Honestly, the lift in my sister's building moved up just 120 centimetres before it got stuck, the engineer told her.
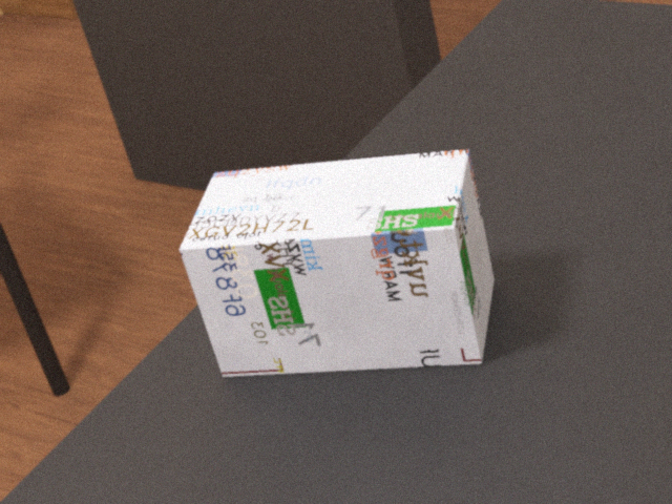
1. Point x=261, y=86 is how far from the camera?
230 centimetres
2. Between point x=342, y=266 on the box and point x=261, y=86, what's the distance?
172.2 centimetres
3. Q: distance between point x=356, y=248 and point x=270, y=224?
4.3 centimetres
